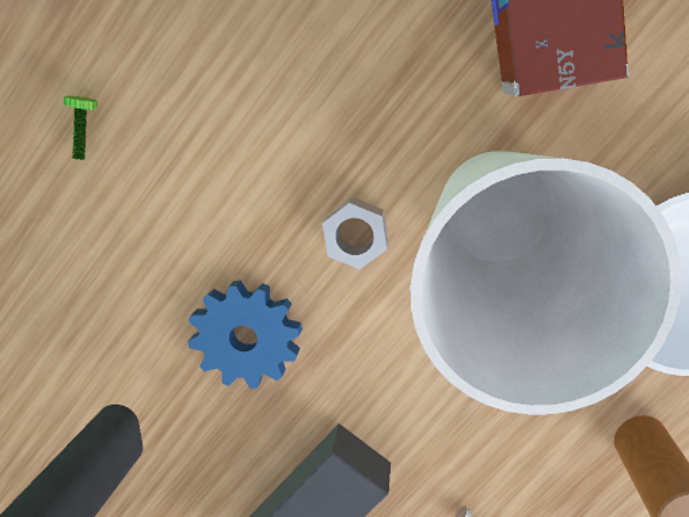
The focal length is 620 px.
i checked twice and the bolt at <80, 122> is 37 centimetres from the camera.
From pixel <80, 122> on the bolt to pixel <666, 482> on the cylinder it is 38.8 centimetres.
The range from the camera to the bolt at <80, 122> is 37 centimetres.
